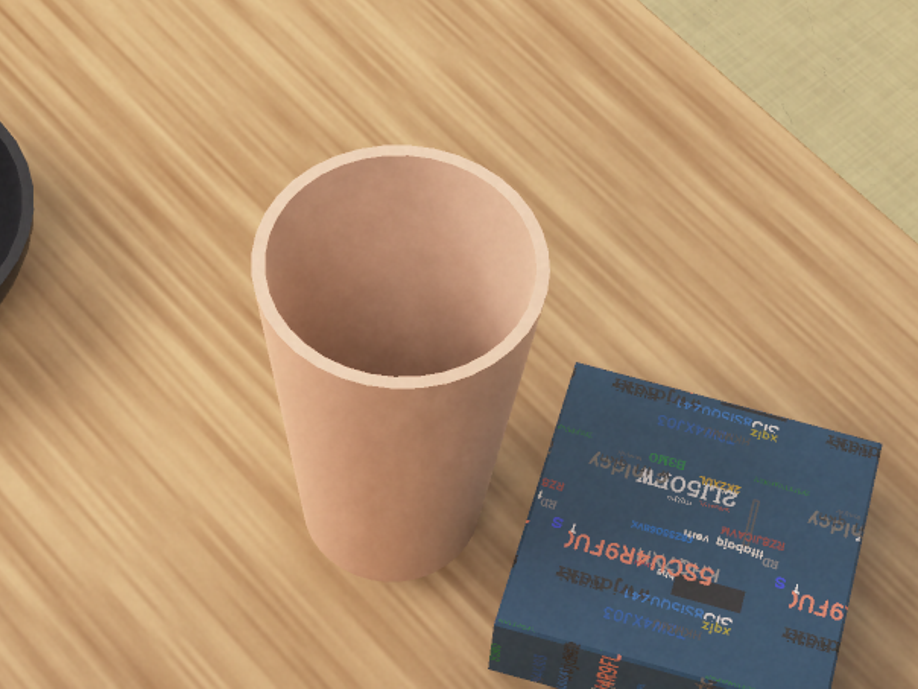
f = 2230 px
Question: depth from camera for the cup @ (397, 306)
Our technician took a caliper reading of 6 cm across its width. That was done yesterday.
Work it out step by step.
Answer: Real size ≈ 6.0 cm (as stated)
Edge pixels: (277, 388), (534, 331)
Size in the image = √((534 − 277)² + (388 − 331)²) = 263 px
Distance from the camera = focal length × real size ÷ size in the image = 2230 × 6.0 ÷ 263 = 50.9 cm
